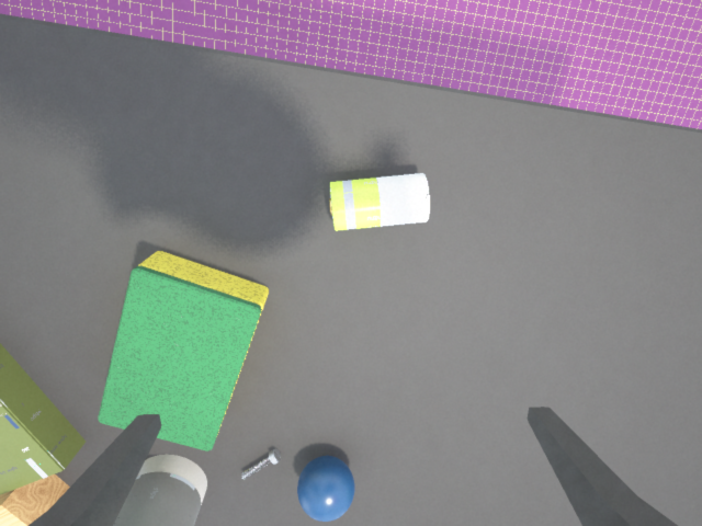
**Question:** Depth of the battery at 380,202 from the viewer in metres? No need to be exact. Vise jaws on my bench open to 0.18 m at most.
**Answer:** 0.2

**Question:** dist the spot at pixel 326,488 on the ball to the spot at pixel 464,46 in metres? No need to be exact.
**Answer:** 0.9

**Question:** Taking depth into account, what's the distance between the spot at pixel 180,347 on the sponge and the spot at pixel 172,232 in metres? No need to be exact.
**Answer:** 0.07

